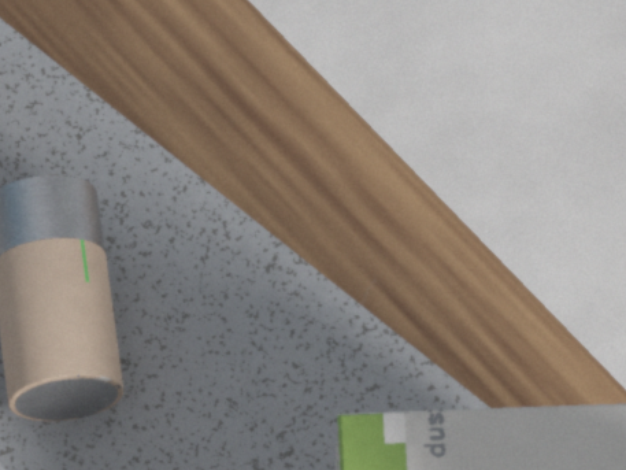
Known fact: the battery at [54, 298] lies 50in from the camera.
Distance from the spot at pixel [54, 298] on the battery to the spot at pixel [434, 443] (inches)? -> roughly 4.8in
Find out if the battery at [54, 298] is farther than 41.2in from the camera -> yes
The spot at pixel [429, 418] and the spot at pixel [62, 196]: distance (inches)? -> roughly 5.3in
